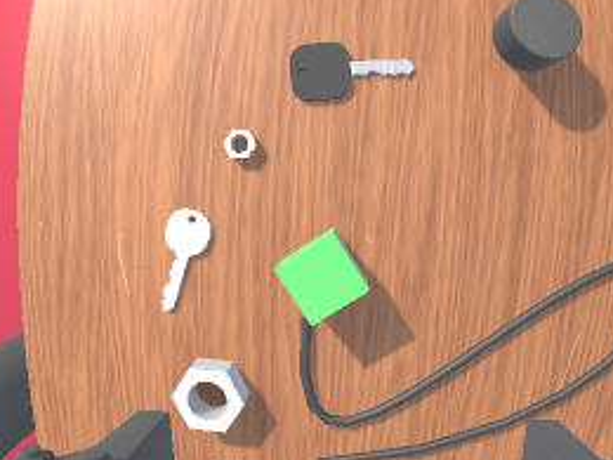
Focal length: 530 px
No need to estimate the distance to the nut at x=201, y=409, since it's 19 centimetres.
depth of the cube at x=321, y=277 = 17 centimetres
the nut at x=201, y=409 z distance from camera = 19 centimetres
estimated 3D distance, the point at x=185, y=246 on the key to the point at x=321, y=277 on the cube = 5 centimetres
